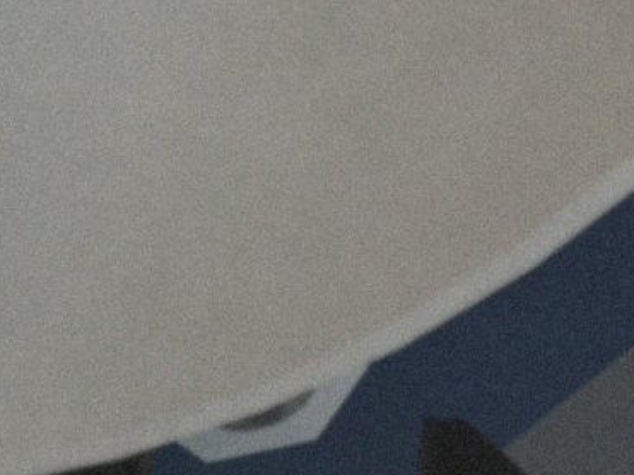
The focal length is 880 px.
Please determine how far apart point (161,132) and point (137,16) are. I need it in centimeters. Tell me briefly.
They're about 1.3 centimetres apart.
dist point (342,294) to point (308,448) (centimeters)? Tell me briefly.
That's roughly 11.5 centimetres.
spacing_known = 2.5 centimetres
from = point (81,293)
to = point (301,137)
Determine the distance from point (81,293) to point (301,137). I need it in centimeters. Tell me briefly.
Using the given value, 2.5 centimetres.
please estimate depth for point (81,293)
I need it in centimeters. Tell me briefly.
It's 8 centimetres away.
